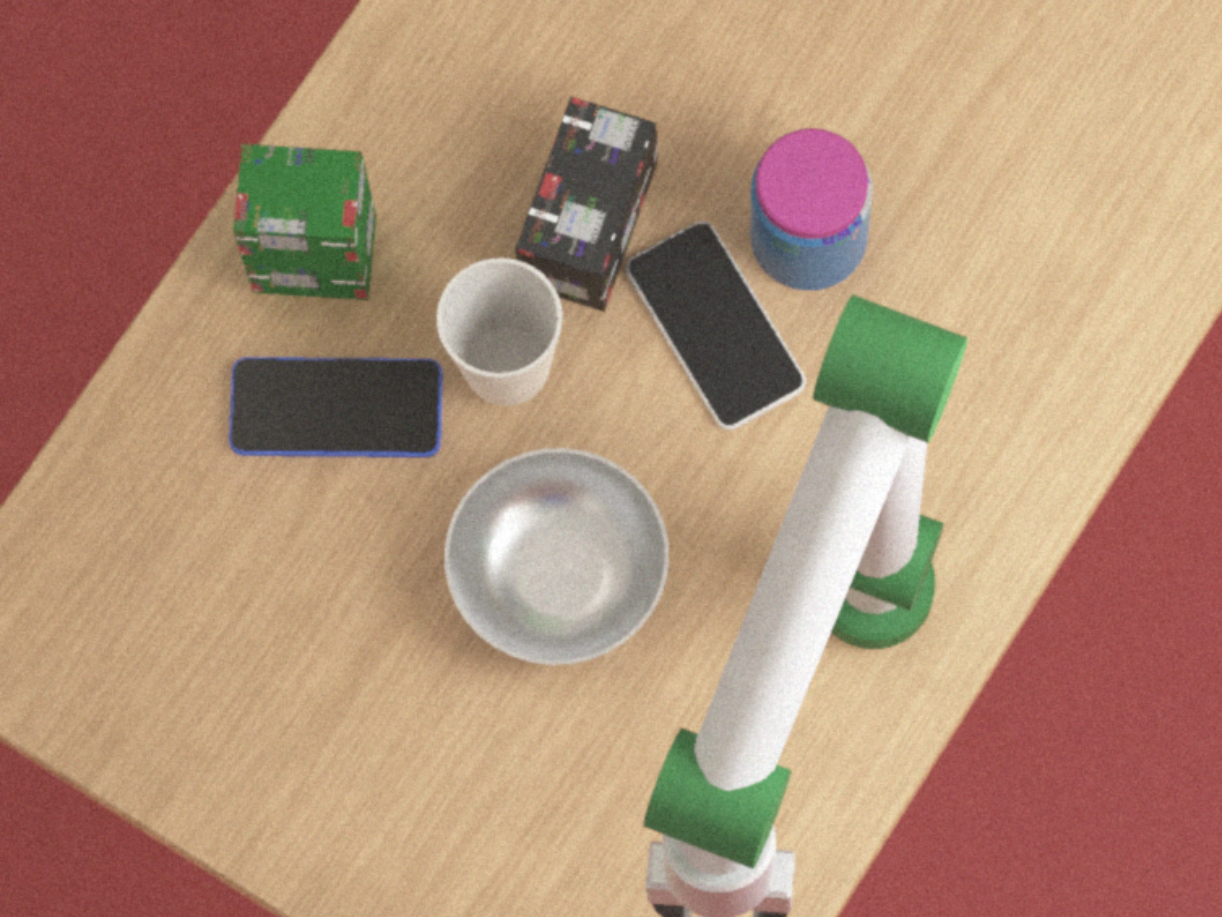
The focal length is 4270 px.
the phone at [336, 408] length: 0.5 feet
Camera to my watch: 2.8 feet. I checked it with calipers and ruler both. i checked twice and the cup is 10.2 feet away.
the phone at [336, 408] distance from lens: 10.1 feet
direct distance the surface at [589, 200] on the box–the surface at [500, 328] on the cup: 0.4 feet
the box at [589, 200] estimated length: 0.4 feet
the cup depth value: 10.2 feet
